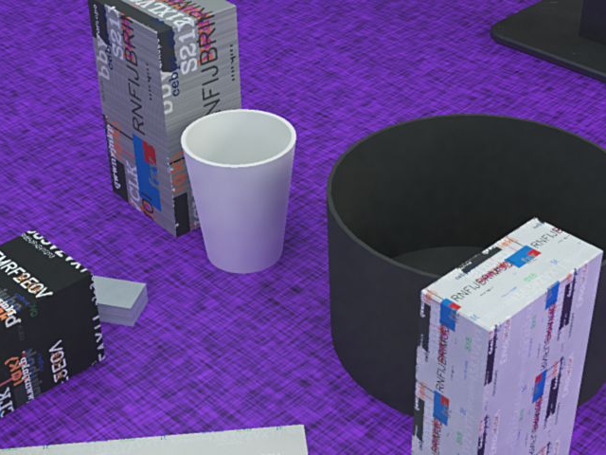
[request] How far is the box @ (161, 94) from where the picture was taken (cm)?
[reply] 79.8 centimetres
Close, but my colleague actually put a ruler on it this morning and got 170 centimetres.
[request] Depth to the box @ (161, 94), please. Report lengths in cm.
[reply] 170 centimetres
